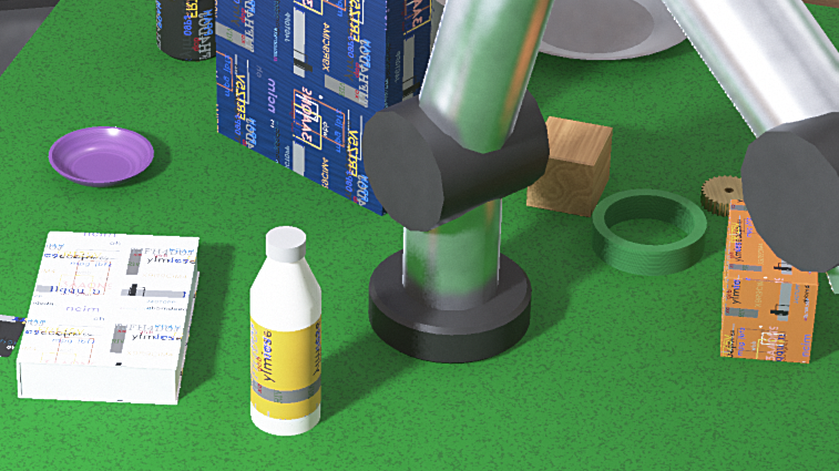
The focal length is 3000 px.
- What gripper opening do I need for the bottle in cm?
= 5
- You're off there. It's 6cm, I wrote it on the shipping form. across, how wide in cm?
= 6
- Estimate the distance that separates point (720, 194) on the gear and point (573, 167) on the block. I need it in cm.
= 15
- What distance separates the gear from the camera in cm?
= 292
